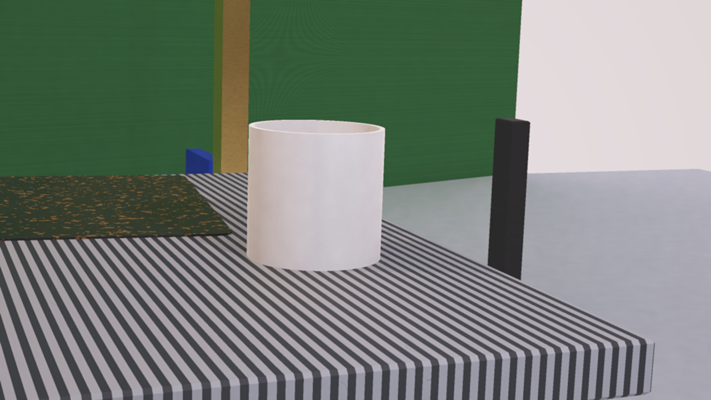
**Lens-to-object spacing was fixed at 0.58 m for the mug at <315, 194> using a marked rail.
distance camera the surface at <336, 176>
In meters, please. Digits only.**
0.58

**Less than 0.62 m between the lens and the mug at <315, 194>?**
yes

